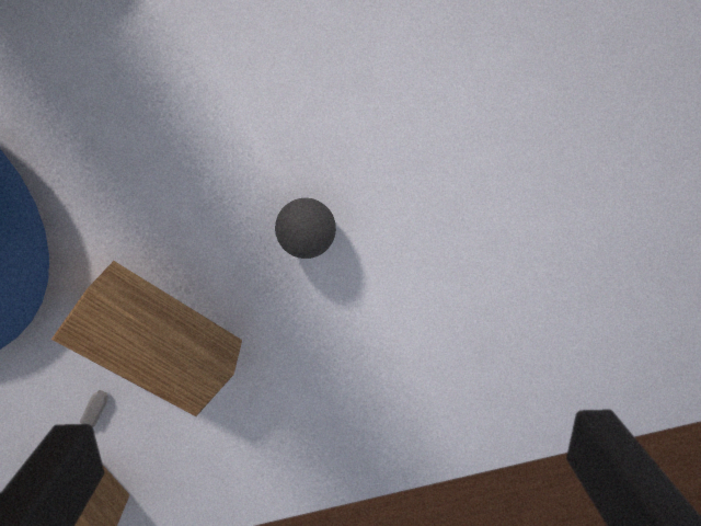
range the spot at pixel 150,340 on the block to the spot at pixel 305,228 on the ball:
126 millimeters
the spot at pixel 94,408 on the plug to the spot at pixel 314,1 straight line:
337 millimeters
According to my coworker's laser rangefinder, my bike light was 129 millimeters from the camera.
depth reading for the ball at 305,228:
287 millimeters
